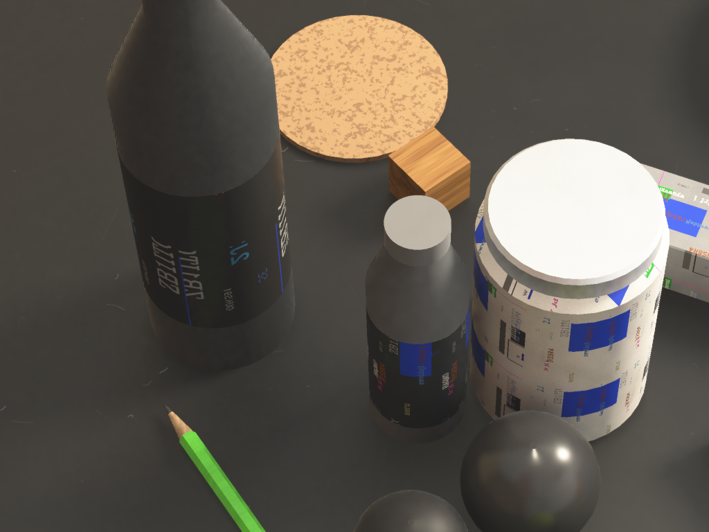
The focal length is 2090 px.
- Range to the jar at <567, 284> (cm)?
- Around 92.8 cm
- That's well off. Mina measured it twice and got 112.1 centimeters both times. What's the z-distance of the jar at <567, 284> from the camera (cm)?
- 112.1 cm
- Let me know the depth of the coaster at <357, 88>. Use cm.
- Around 141.7 cm
